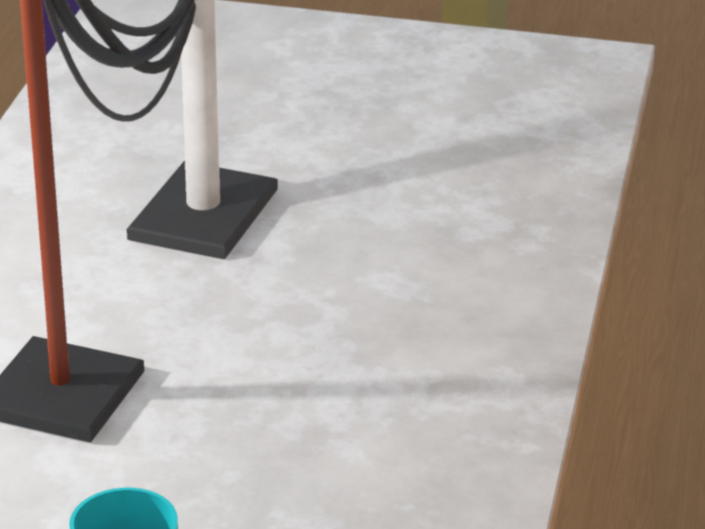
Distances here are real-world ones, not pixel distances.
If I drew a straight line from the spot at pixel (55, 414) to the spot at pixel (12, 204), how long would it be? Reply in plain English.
0.34 m
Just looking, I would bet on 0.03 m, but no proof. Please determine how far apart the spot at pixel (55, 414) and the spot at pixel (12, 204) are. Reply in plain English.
Approximately 0.34 m.
